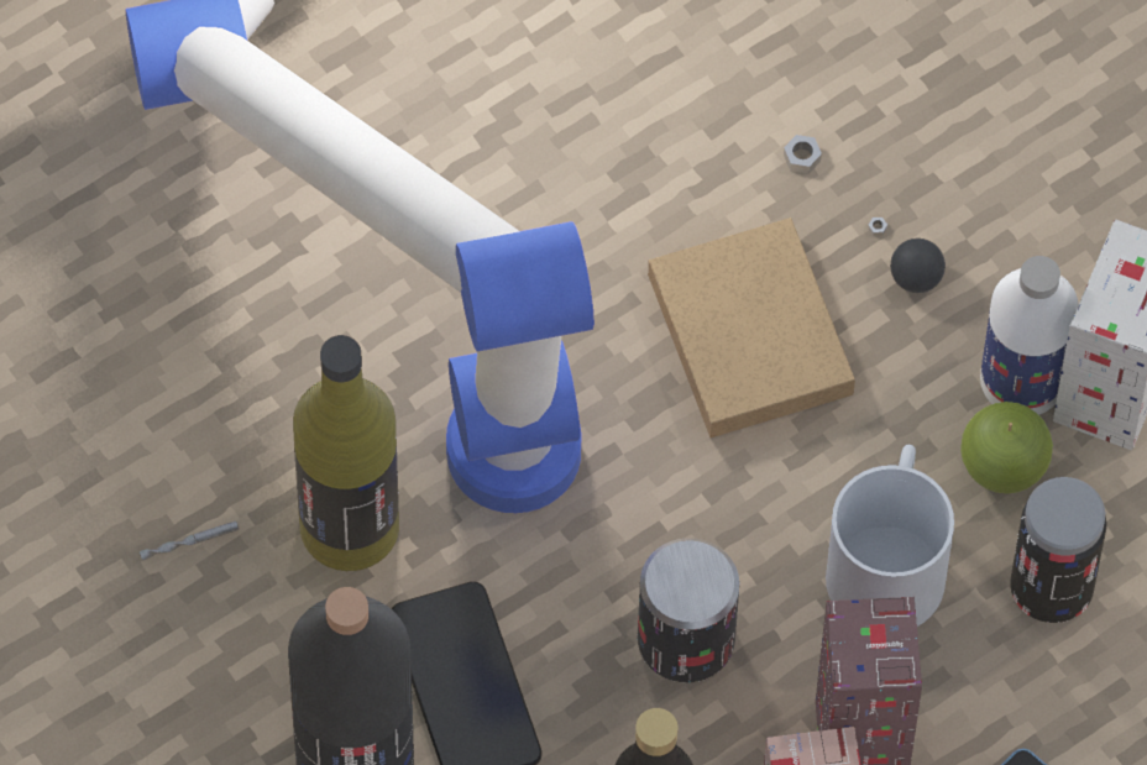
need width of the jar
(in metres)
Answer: 0.06
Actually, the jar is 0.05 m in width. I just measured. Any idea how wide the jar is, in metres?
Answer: 0.05
